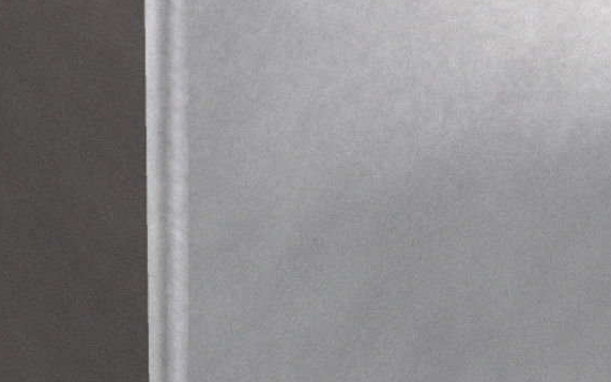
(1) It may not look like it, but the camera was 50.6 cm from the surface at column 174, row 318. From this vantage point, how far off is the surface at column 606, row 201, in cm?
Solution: 60.2 cm
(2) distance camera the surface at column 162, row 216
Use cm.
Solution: 49.1 cm
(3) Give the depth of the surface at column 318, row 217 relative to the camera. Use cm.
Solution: 51.9 cm
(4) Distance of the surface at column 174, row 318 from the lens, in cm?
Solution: 50.6 cm
